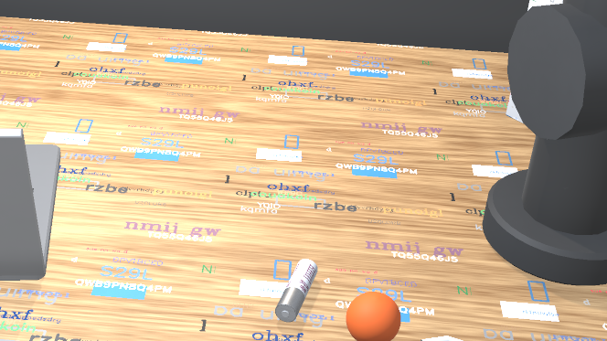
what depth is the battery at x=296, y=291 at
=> around 84.6 cm
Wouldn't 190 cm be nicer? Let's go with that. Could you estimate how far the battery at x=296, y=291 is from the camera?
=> around 84.6 cm
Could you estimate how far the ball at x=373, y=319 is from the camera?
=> around 79.8 cm
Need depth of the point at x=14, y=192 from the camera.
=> around 75.5 cm
